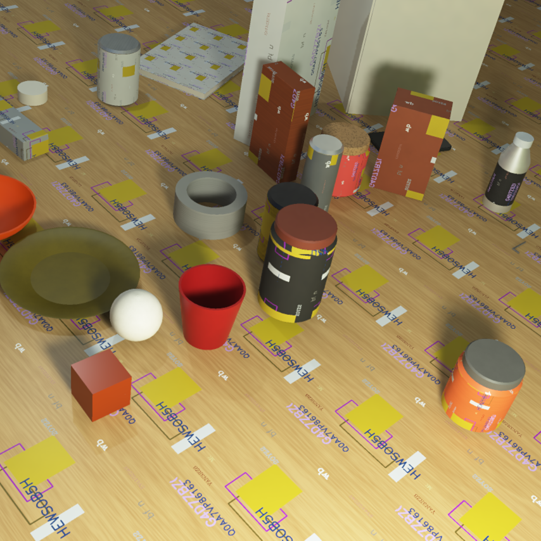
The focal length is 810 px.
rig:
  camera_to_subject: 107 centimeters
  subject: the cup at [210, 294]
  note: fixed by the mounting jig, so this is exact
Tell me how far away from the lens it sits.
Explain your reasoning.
Distance = 107.0 cm (given)
So the depth is 107.0 cm.
